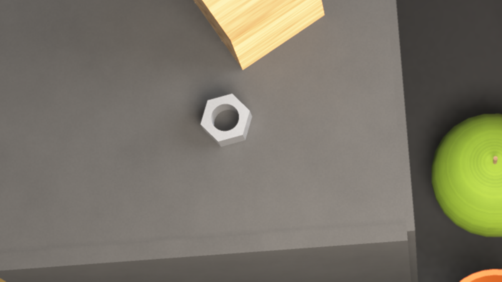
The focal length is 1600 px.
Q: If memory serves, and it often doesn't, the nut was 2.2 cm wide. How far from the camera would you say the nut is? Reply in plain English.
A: About 70.3 cm.
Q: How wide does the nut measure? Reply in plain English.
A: Somewhere near 2.3 cm.
